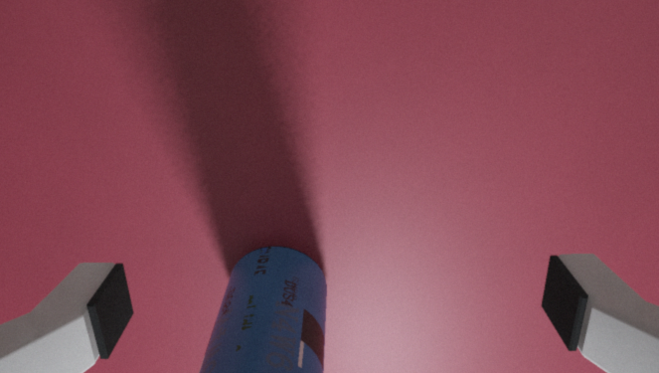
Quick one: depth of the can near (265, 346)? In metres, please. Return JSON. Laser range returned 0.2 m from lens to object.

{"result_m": 0.2}

